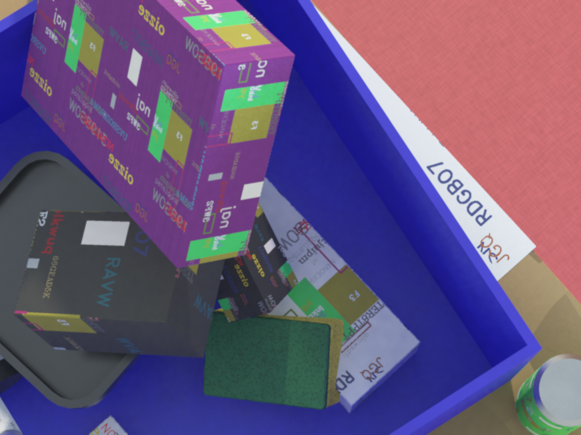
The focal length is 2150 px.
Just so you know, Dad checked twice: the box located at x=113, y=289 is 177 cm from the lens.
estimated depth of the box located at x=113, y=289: 177 cm
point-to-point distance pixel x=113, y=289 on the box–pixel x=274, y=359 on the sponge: 19 cm
